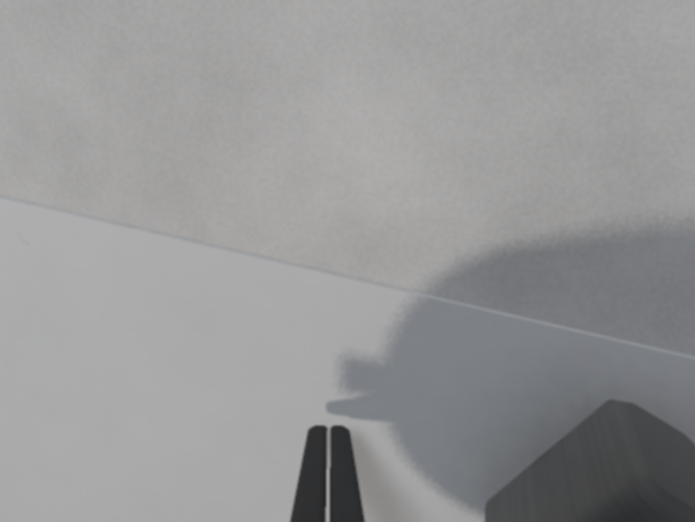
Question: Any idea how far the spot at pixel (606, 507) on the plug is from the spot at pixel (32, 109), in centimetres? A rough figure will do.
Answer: 14 centimetres

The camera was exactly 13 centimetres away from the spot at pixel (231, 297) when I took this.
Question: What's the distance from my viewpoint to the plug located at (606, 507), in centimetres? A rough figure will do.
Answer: 10 centimetres

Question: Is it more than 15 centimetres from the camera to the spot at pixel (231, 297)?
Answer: nope

